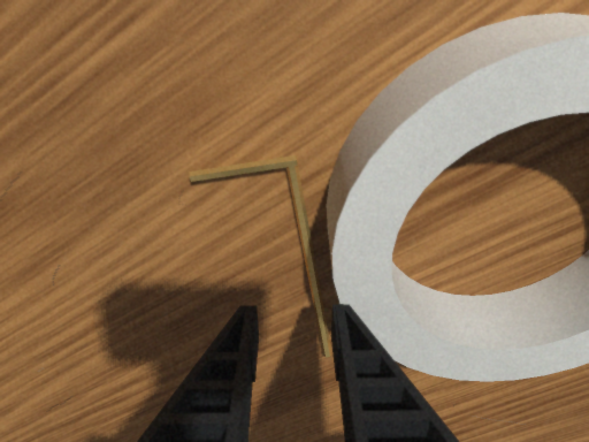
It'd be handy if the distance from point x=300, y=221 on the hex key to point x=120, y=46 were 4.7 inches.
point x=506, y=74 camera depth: 3.5 inches.
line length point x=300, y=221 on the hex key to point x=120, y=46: 2.7 inches.
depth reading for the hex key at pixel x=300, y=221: 5.3 inches.
